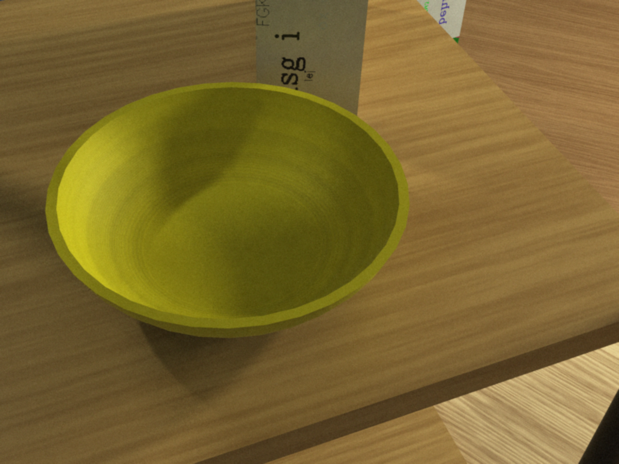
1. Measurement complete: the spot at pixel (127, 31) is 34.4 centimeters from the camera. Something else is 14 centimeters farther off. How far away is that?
48.4 centimeters
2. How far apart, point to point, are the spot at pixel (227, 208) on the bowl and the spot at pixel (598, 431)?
16.5 centimeters
